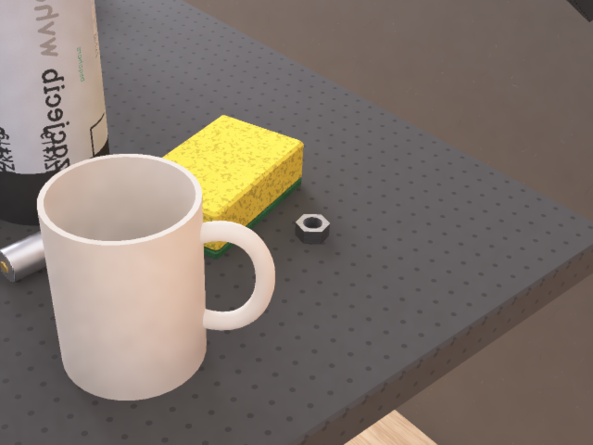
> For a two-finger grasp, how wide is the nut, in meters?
0.021m, roughly.
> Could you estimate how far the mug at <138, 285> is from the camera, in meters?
Close to 0.401m.
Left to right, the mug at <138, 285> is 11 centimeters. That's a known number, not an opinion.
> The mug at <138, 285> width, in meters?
0.11m
